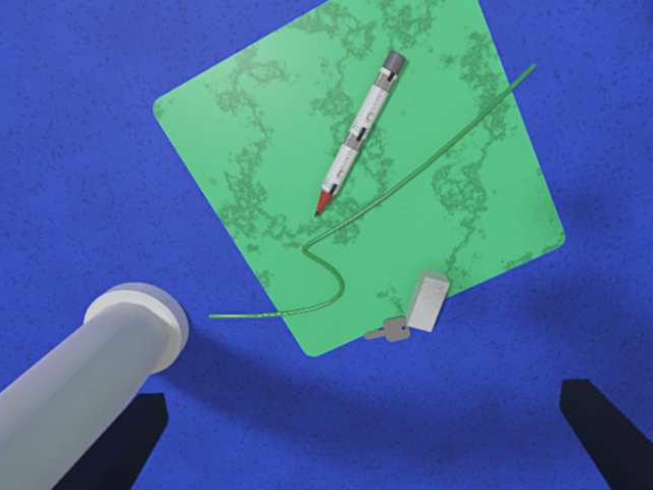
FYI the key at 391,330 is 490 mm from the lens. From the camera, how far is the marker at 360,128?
Roughly 410 mm
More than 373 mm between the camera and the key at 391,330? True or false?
True
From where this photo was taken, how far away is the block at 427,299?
Roughly 452 mm
